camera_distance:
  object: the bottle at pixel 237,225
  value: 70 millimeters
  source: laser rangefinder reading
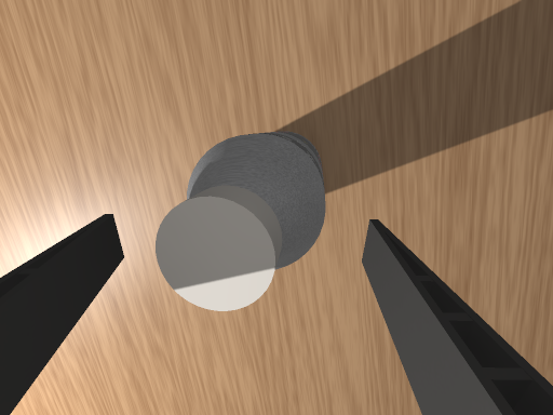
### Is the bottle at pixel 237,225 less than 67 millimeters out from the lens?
No.

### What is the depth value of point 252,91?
Approx. 211 millimeters.

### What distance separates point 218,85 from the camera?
Approx. 213 millimeters.

